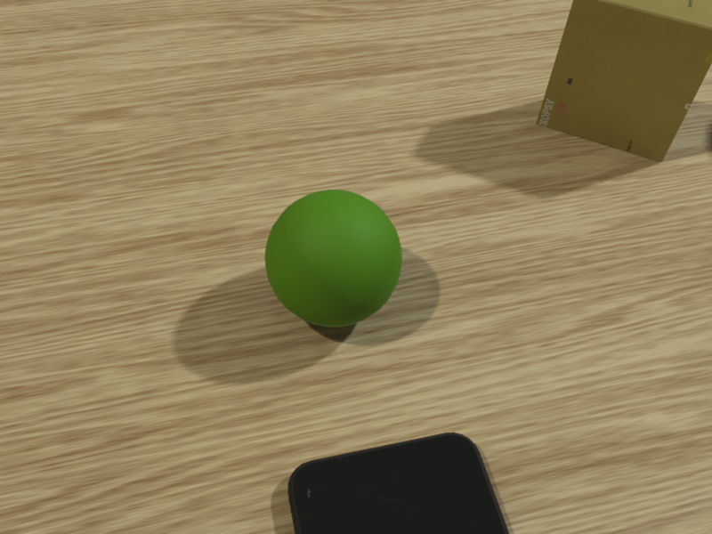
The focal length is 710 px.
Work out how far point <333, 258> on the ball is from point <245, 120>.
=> about 15.6 centimeters
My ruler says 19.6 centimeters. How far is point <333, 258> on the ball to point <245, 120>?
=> 19.6 centimeters
